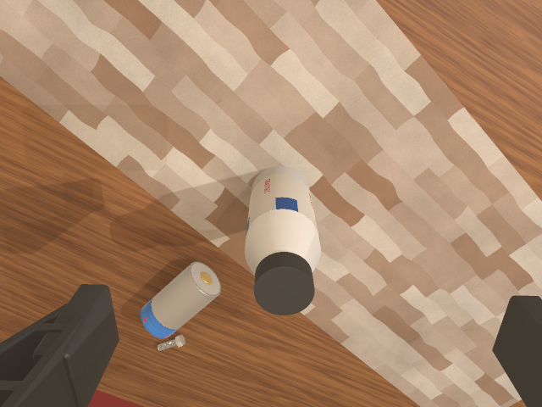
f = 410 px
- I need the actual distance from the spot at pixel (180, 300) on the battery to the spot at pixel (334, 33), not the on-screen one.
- 0.218m
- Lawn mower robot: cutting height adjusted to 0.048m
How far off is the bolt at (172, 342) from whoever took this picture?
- 0.366m
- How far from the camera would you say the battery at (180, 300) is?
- 0.313m
